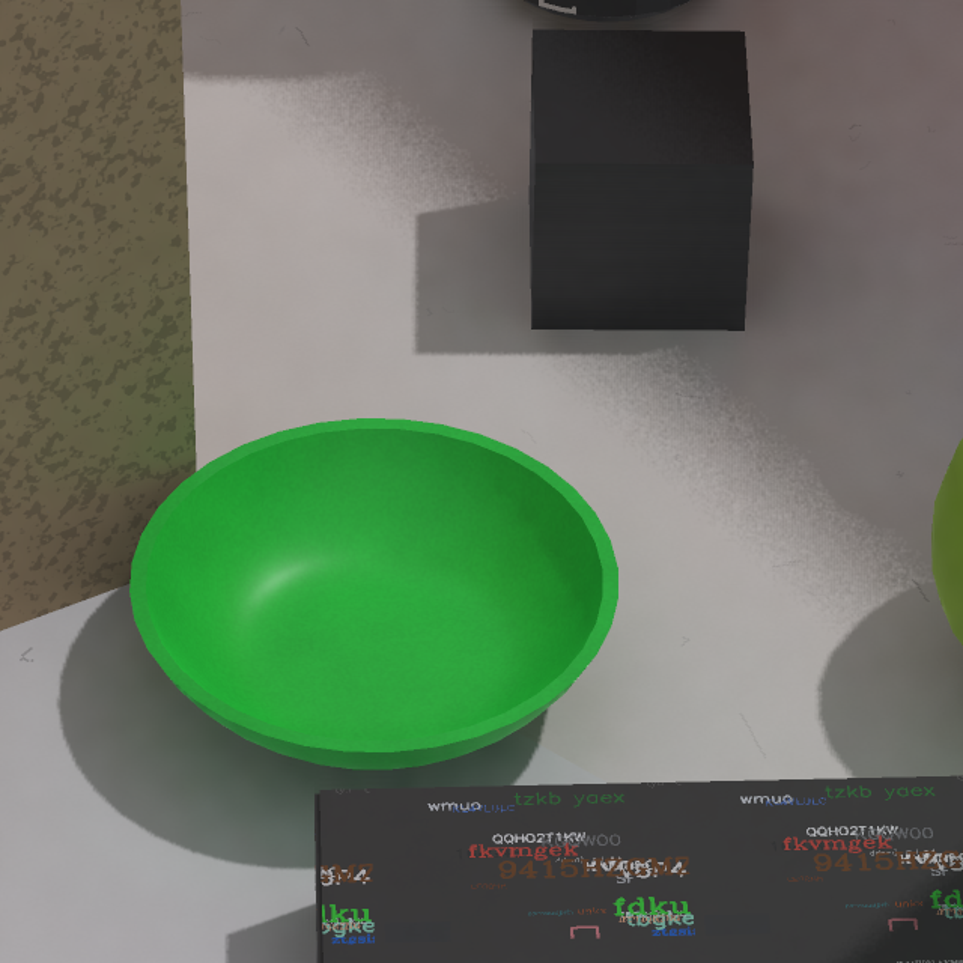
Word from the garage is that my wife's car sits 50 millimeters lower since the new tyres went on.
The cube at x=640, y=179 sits 1097 millimeters from the camera.
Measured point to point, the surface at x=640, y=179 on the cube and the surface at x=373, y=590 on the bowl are 105 millimeters apart.
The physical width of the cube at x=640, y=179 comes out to 44 millimeters.
